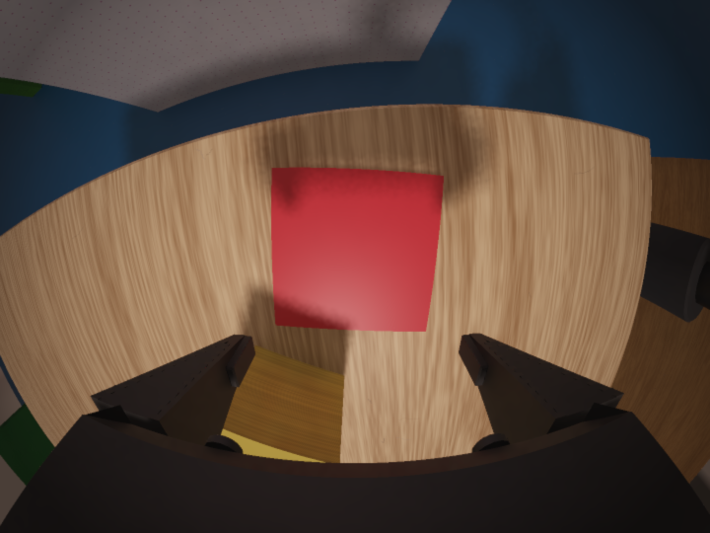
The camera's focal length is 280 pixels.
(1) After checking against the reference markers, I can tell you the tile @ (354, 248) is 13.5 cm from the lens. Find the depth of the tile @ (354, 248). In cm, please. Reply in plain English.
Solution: It's 13.5 cm away.
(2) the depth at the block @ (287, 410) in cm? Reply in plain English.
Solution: That's 11.7 cm.
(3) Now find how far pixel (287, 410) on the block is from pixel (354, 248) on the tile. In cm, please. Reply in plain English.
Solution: Straight line: 8.3 cm.
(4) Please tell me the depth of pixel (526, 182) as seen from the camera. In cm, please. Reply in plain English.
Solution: 12.7 cm.
